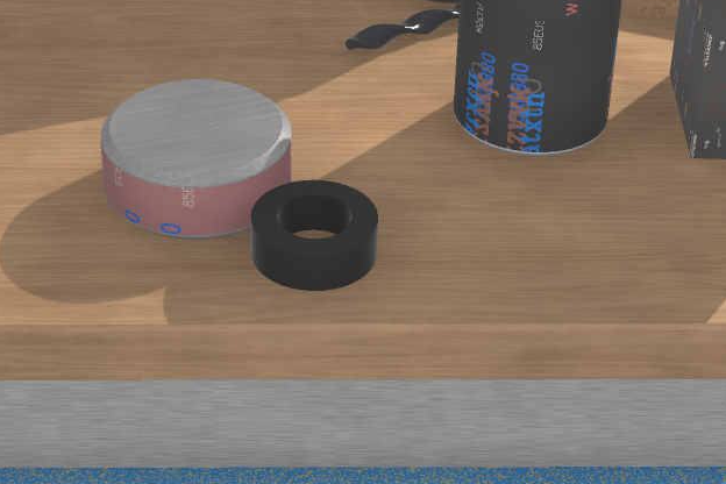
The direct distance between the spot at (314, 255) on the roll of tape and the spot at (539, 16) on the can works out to 15 cm.
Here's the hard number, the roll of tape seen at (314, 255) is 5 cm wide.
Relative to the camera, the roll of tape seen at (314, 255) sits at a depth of 70 cm.
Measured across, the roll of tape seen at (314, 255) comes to 5 cm.
